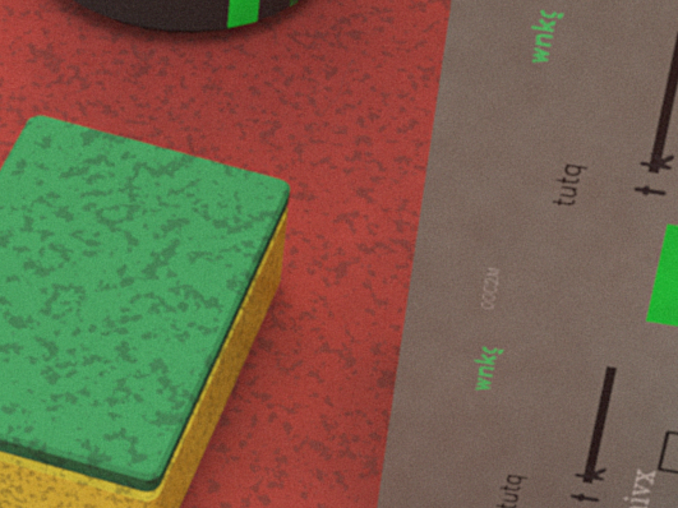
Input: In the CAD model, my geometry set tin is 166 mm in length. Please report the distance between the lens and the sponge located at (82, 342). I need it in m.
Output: approx. 0.744 metres
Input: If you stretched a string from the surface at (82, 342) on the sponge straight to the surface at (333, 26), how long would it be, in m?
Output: approx. 0.171 metres
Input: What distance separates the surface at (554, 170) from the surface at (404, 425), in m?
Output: approx. 0.086 metres
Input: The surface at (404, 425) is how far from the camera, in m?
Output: approx. 0.73 metres
